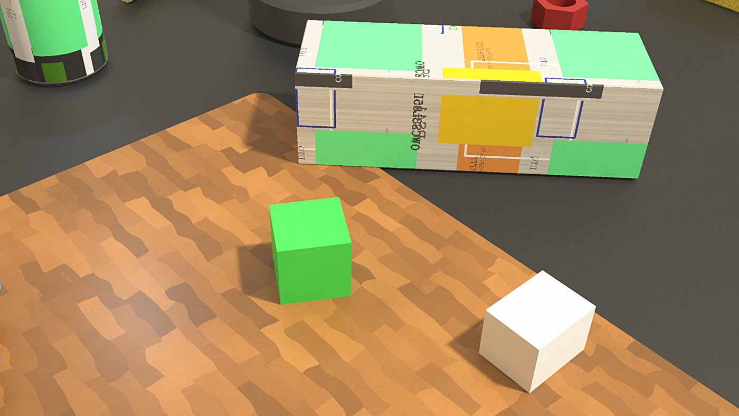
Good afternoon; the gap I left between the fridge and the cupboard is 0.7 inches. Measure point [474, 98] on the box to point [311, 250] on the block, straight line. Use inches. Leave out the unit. 5.8
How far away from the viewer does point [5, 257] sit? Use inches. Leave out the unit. 17.5
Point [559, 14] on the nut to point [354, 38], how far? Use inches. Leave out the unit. 8.9
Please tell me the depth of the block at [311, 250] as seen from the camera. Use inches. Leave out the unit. 15.8
